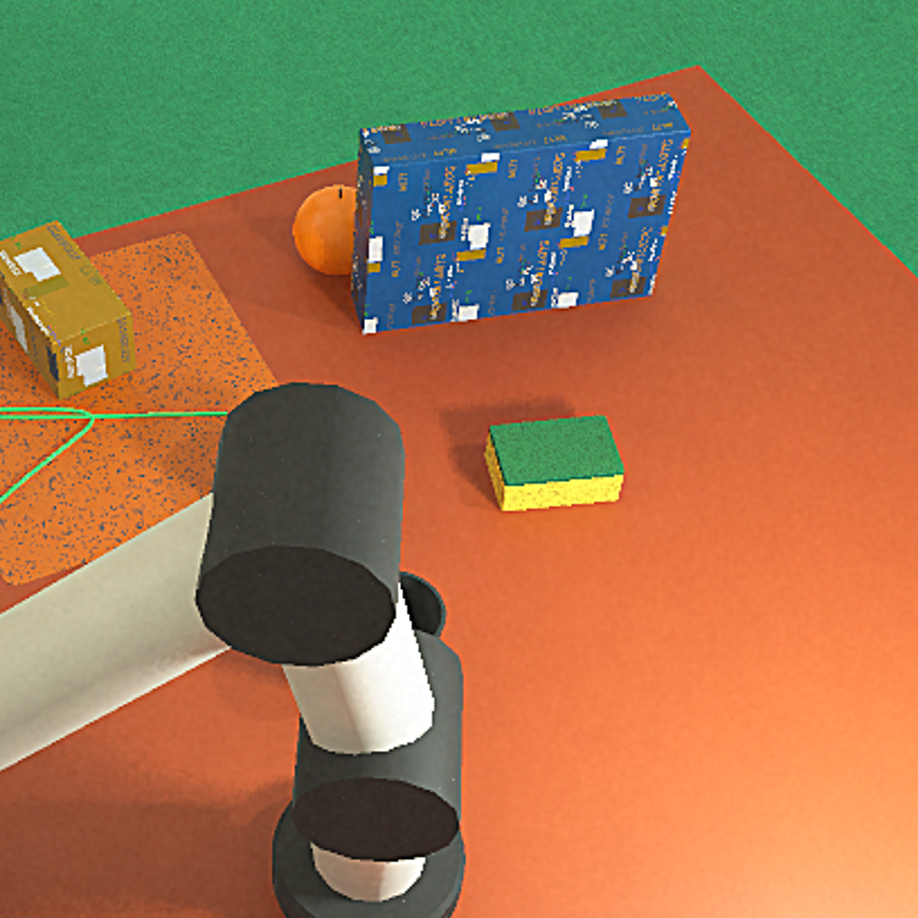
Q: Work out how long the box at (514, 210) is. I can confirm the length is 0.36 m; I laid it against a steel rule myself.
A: 0.36 m
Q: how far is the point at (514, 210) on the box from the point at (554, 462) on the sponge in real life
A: 0.29 m
